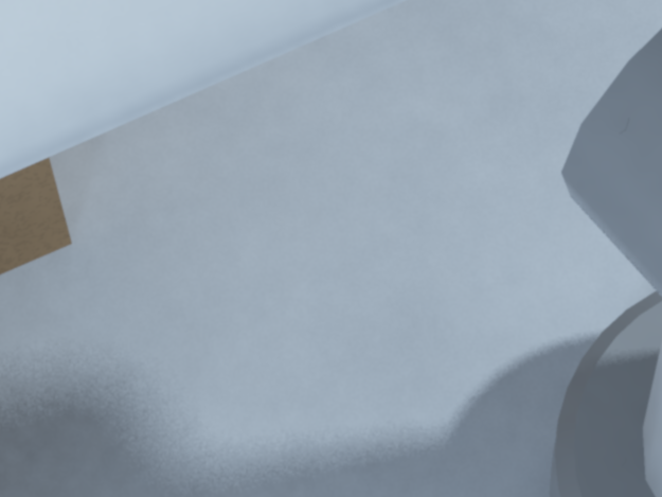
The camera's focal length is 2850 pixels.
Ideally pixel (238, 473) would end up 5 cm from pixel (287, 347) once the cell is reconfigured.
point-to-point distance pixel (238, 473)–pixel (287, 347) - 3 cm
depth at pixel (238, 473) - 67 cm
